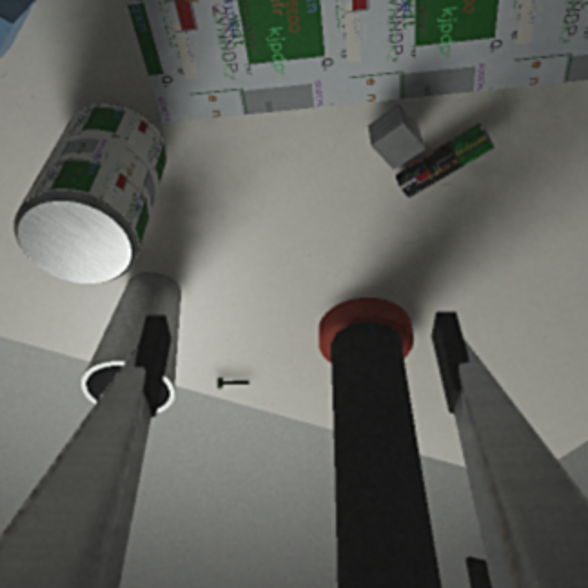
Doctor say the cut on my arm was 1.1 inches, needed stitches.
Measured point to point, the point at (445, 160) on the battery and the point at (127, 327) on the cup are 10.8 inches apart.
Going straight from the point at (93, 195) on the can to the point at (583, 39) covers 12.6 inches.
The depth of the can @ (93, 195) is 13.2 inches.
